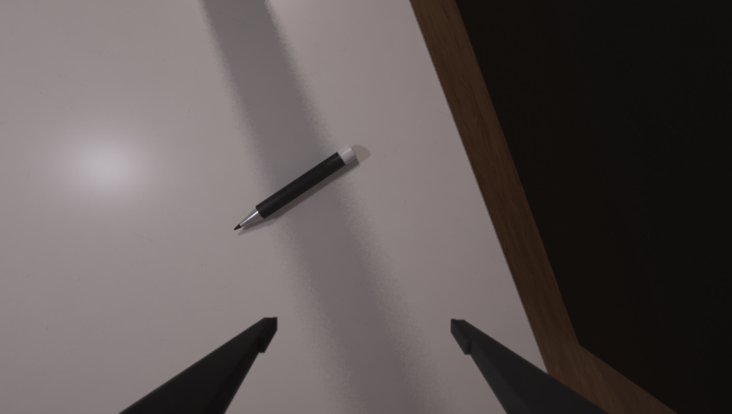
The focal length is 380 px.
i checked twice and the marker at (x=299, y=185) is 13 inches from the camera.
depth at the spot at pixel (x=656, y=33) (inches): 16.7
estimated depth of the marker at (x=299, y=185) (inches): 13
